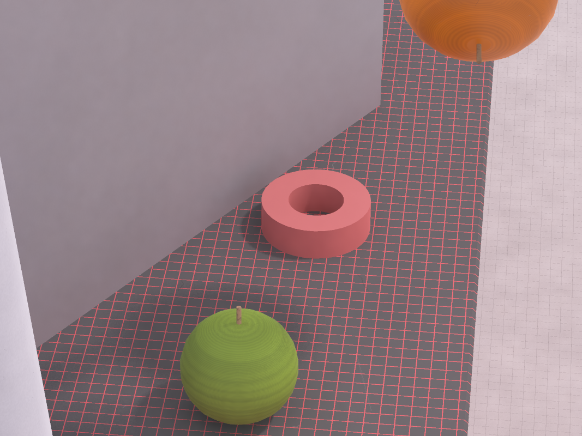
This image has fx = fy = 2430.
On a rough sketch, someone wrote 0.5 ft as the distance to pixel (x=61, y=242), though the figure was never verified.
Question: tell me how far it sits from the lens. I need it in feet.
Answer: Approximately 4.2 ft.

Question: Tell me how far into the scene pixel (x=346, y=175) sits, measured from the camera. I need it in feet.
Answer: I'd say 4.6 ft.

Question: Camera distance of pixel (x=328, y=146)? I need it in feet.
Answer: It's about 4.8 ft away.

